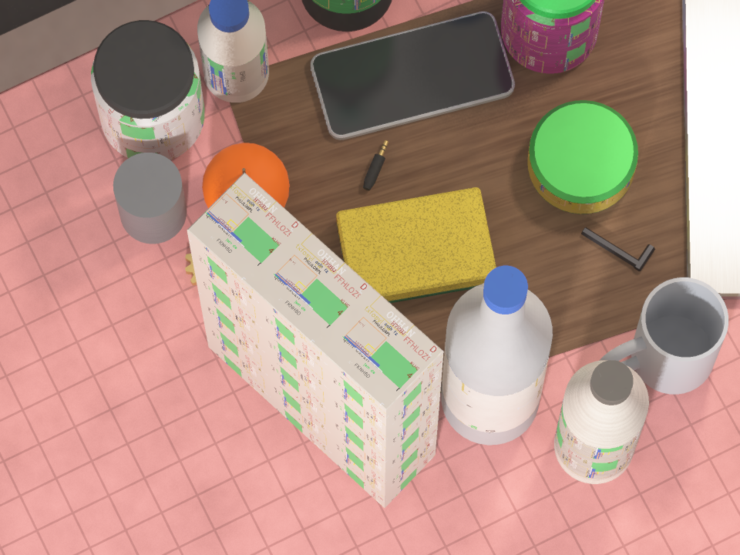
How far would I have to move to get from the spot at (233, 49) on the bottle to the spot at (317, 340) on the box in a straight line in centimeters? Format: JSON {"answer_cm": 35}
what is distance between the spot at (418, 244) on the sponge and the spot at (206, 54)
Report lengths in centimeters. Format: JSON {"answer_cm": 22}
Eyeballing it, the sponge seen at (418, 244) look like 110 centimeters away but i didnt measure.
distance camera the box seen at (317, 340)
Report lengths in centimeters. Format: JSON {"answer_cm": 217}
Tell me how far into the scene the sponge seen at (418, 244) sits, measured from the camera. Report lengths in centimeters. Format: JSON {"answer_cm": 248}
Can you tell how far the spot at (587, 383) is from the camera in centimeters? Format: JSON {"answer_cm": 231}
